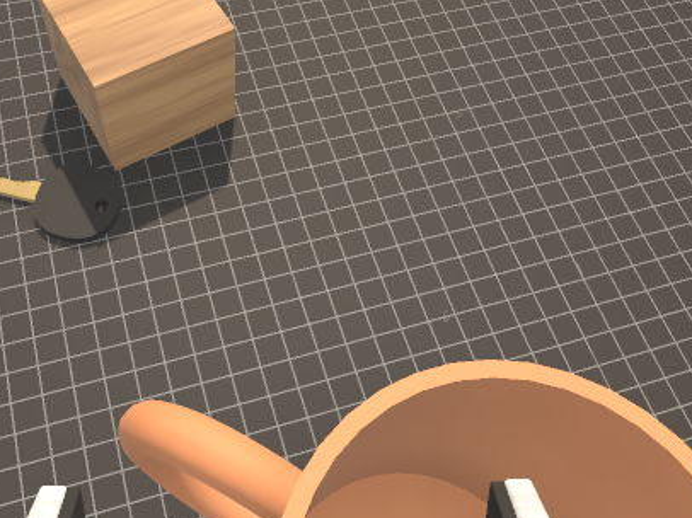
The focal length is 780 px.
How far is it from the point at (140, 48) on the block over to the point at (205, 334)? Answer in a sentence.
In the real scene, the point at (140, 48) on the block and the point at (205, 334) are separated by 8.1 centimeters, point to point.
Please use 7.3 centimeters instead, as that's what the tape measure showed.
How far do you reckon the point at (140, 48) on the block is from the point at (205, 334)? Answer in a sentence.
The vector from the point at (140, 48) on the block to the point at (205, 334) has a length of 7.3 centimeters.
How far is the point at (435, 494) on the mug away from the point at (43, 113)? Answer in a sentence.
The segment joining the point at (435, 494) on the mug and the point at (43, 113) has a length of 14.8 centimeters.
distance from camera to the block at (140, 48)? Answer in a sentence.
The camera is separated from the block at (140, 48) by 18.5 centimeters.
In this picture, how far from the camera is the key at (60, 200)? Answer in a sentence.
The distance between the lens and the key at (60, 200) is 20.4 centimeters.
